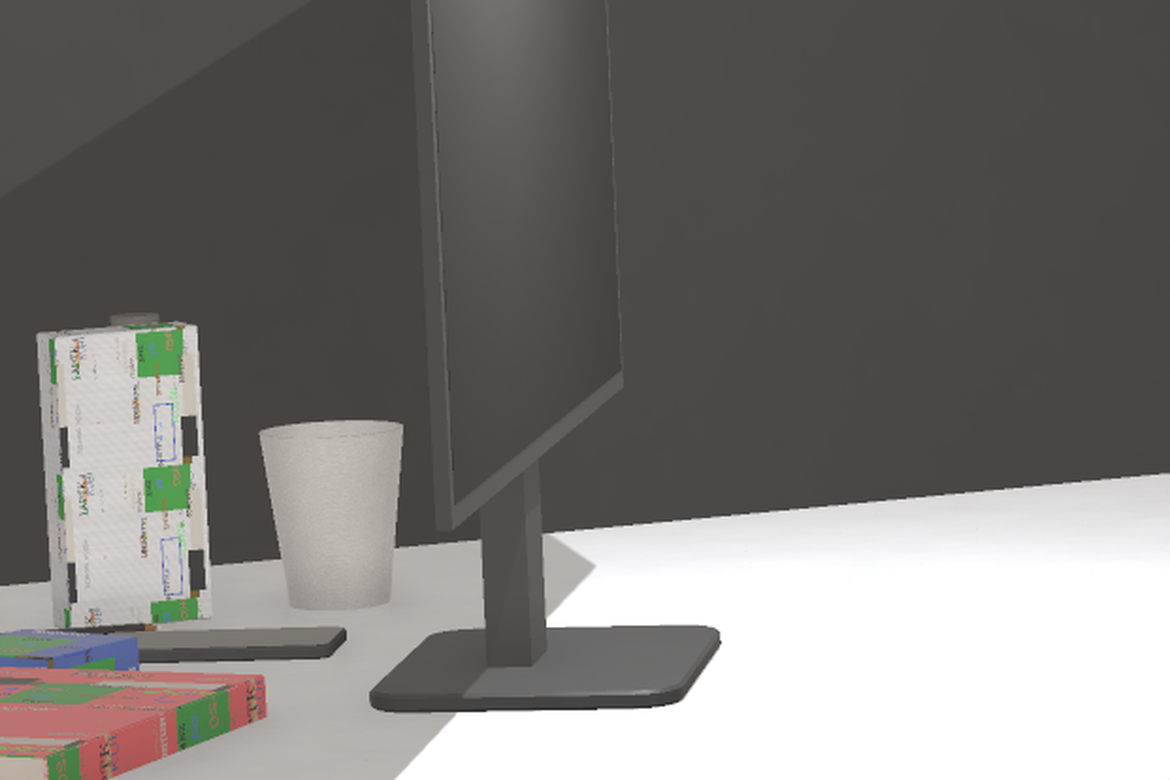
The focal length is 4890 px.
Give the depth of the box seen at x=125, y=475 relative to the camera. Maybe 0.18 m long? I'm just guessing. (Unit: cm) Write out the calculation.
Physical span ≈ 17.8 cm
Endpoints: (116, 327), (133, 622)
Apparent span = √((133 − 116)² + (622 − 327)²) = 295 px
Depth = focal length × physical span / apparent span = 4890 × 17.8 / 295 = 295.1 cm
